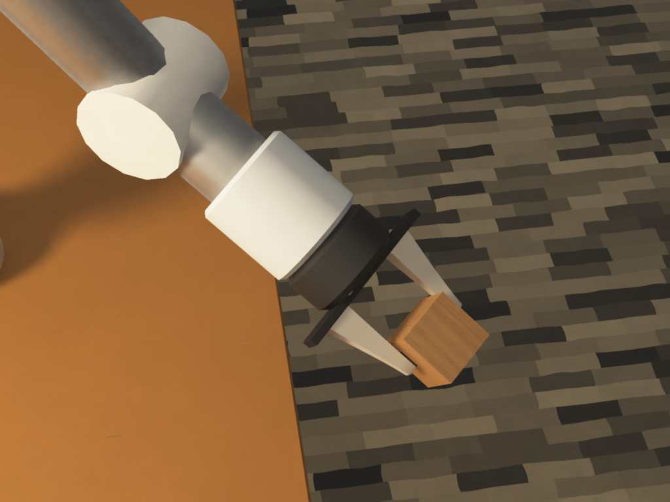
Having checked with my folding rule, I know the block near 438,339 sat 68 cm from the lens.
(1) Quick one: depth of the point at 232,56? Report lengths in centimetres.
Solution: 98.8
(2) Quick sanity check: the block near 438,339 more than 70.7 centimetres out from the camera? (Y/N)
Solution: N
